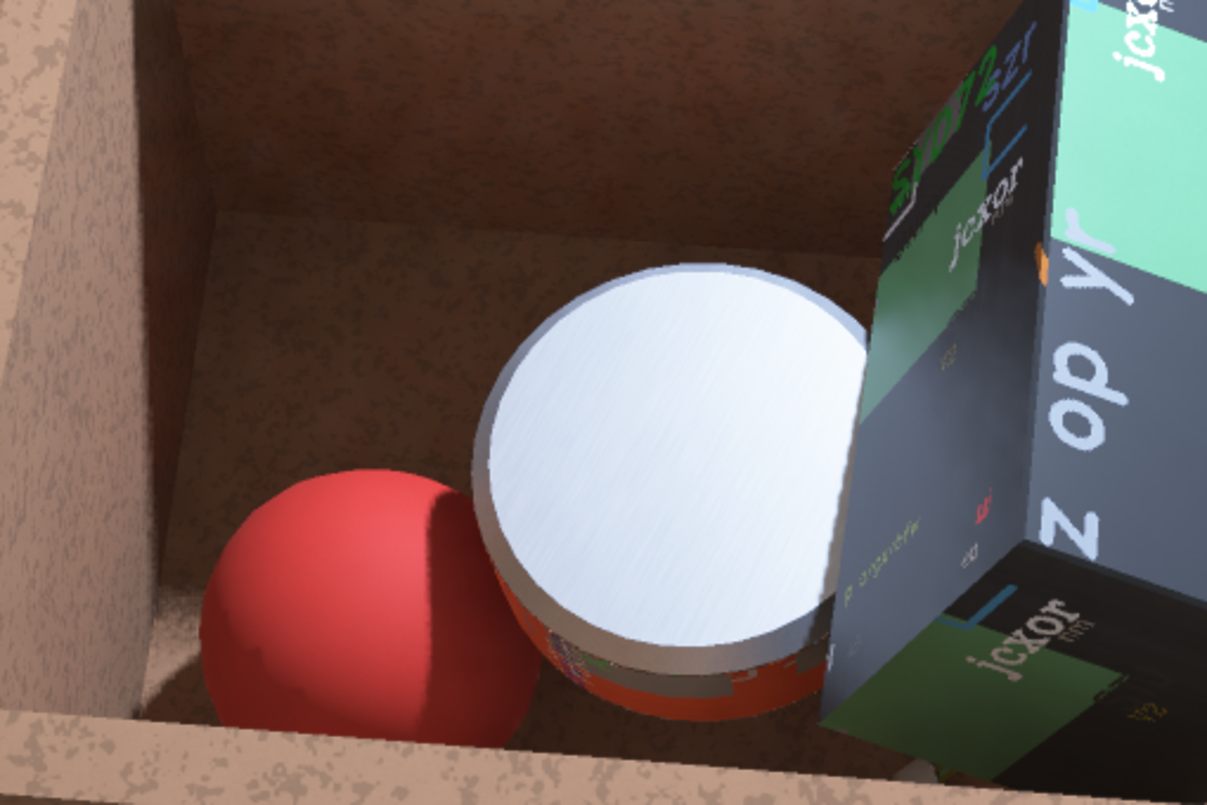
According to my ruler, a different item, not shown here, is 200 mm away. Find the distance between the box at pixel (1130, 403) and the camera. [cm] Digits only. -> 35.6
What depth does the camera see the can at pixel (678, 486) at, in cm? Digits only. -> 43.5
